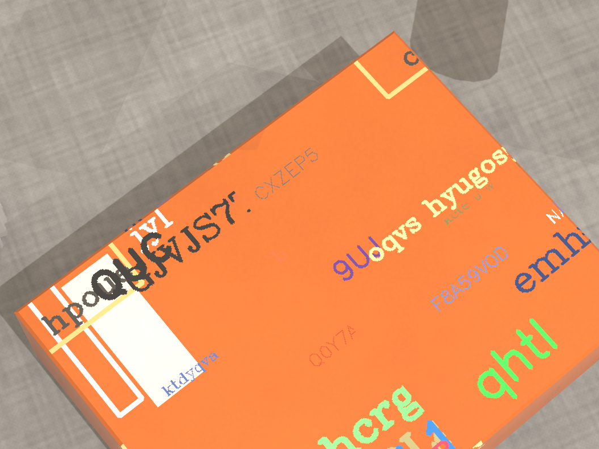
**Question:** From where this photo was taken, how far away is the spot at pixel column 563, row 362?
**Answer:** roughly 360 mm

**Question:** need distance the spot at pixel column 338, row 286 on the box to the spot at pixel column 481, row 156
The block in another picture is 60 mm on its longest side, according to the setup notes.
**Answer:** roughly 49 mm

